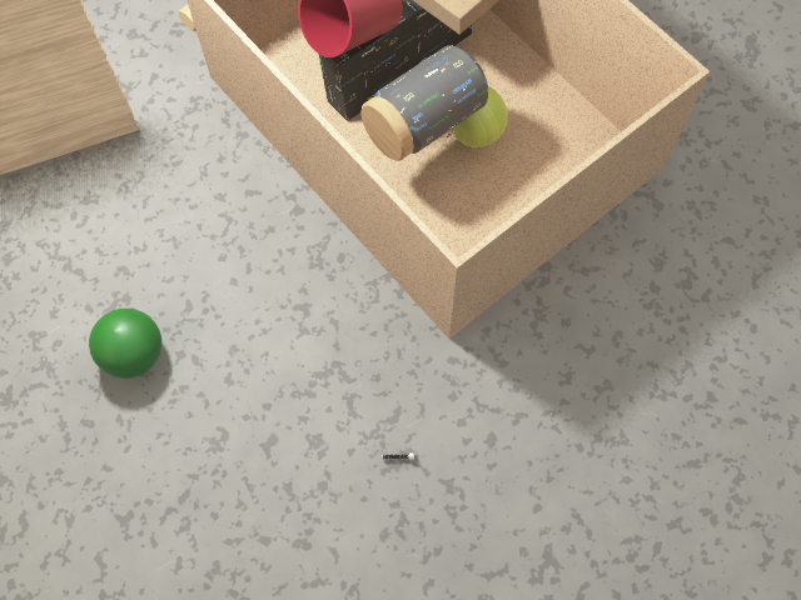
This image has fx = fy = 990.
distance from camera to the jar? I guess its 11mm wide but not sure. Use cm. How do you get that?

True size ≈ 6.7 cm
Opposite edges: (405, 72), (445, 131)
Apparent size = √((445 - 405)² + (131 - 72)²) = 71 px
Distance = focal length · true size / apparent size = 990 · 6.7 / 71 = 93.4 cm
